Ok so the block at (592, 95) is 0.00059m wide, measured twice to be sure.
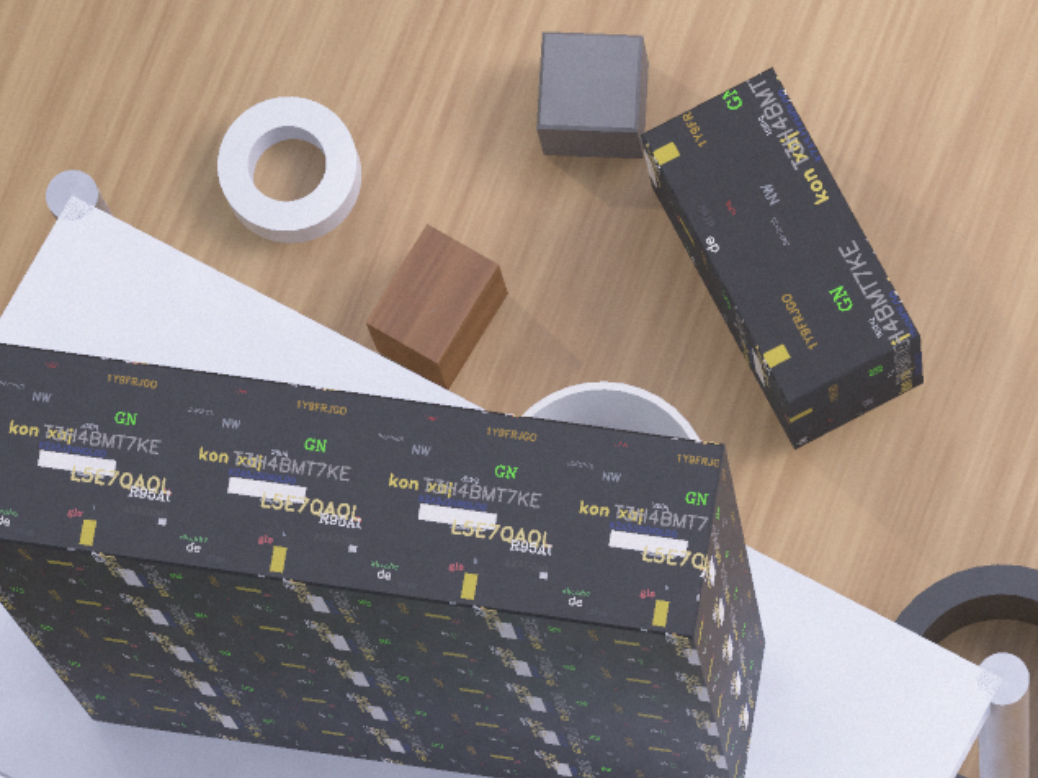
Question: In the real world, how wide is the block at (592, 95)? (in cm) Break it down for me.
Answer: 0.00059m can't be right, so I'll go by the picture.
Depth ≈ 245.6 cm
Edges: (538, 93), (645, 97)
Span in the image = √((645 − 538)² + (97 − 93)²) = 107 px
Focal length ≈ 6100 px
Real span = depth × span in the image ÷ focal length = 245.6 × 107 ÷ 6100 = 4.3 cm
